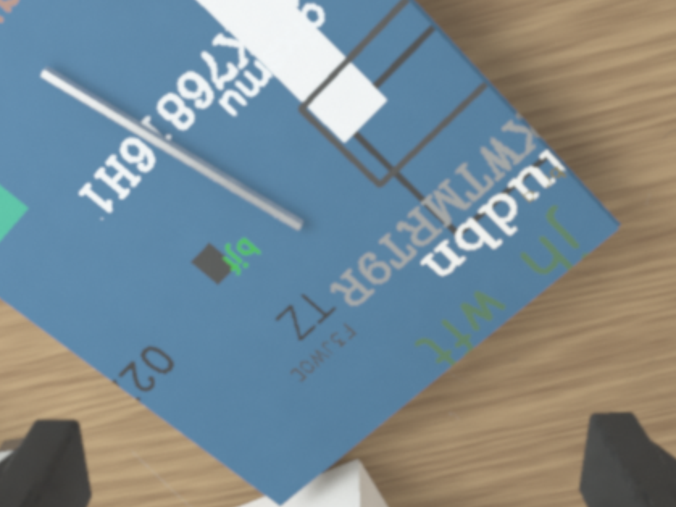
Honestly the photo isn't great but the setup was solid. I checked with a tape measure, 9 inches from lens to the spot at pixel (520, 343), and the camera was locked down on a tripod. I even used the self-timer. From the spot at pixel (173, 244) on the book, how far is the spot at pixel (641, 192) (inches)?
It comes to 5 inches.
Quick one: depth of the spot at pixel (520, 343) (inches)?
That's 9 inches.
